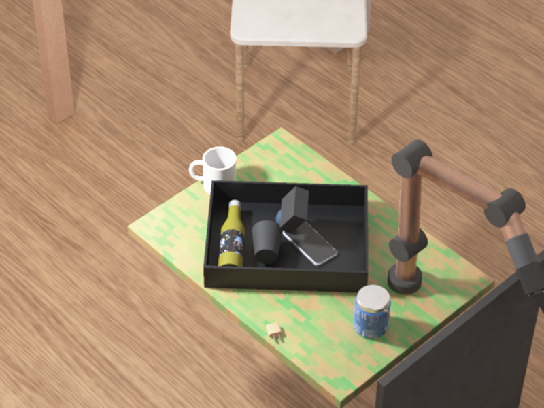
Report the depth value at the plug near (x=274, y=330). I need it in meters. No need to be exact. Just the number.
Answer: 3.6
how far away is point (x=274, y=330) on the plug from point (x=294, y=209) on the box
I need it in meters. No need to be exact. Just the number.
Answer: 0.3
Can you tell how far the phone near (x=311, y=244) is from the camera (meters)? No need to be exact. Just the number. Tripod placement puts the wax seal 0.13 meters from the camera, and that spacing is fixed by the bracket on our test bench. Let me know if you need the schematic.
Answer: 3.8
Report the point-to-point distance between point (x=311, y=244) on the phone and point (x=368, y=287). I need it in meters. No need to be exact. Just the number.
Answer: 0.3
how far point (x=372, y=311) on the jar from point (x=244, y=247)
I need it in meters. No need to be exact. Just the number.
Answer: 0.4
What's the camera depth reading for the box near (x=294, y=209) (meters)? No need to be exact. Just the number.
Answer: 3.7
